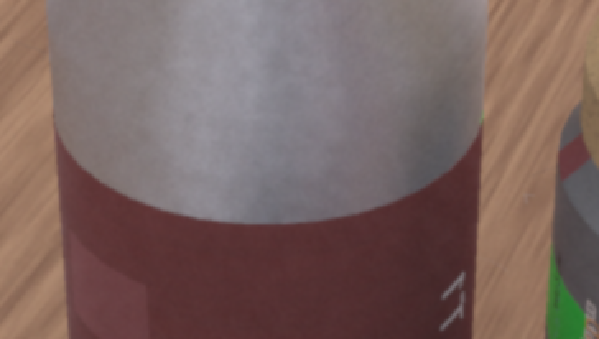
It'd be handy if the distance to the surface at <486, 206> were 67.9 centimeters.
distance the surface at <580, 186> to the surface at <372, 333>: 4.1 centimeters.
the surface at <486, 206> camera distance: 56.7 centimeters.
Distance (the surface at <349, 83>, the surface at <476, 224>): 5.2 centimeters.
